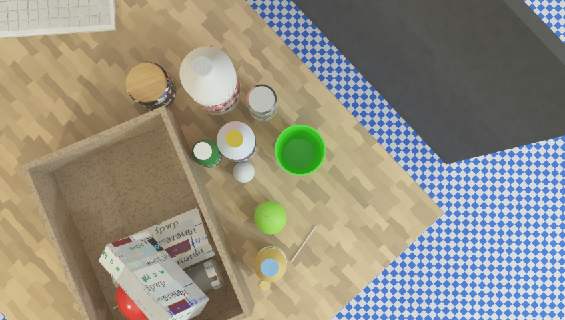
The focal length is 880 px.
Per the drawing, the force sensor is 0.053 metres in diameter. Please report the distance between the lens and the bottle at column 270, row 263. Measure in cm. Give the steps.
Actual span ≈ 5.6 cm
Endpoints: (253, 263), (286, 263)
Span in the image = 286 - 253 = 33 px
Depth = focal length * actual span / span in the image = 880 * 5.6 / 33 = 149.3 cm
